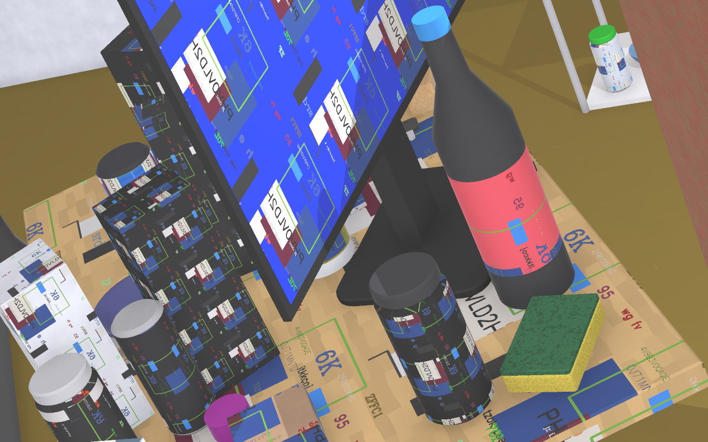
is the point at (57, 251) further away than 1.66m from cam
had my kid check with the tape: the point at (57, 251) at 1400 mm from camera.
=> No.
